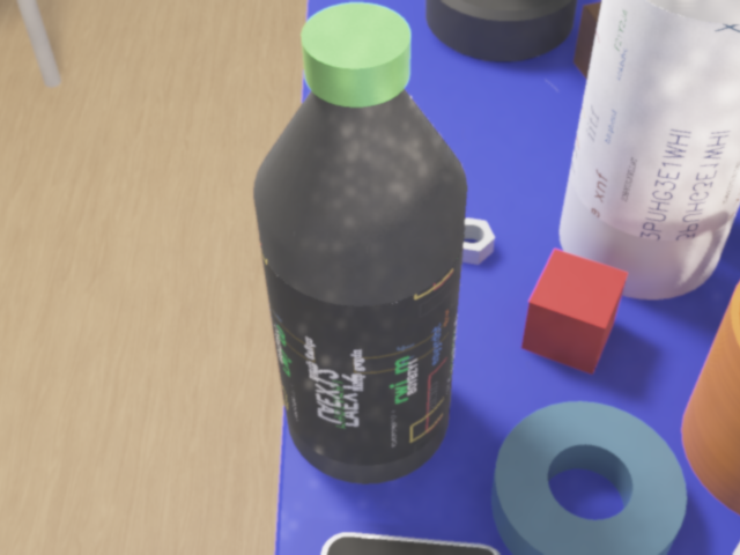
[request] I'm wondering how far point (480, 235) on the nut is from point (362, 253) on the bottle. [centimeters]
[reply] about 19 cm
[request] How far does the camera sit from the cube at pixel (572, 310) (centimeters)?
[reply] about 40.8 cm
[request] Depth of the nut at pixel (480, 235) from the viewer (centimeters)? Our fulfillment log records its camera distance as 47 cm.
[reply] 47 cm
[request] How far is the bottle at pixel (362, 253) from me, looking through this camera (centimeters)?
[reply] about 29 cm
